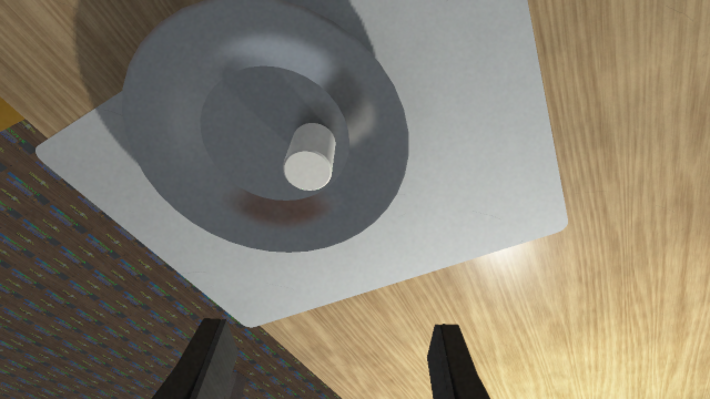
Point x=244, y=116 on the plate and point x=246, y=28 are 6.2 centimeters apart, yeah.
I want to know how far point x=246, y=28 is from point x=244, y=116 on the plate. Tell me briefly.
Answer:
Straight line: 6.2 centimeters.
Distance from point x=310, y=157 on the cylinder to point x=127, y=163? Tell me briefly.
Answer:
Straight line: 16.2 centimeters.
